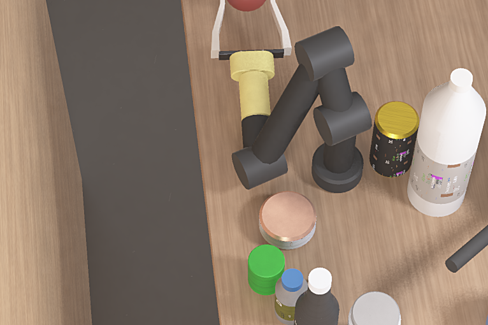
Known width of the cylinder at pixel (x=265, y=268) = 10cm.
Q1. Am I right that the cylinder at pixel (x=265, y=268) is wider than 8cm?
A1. yes

